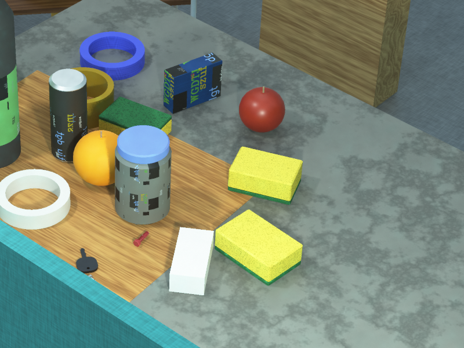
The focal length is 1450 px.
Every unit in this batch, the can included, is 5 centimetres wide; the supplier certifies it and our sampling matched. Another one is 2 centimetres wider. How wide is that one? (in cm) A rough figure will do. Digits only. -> 7
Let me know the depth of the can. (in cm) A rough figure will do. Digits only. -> 198
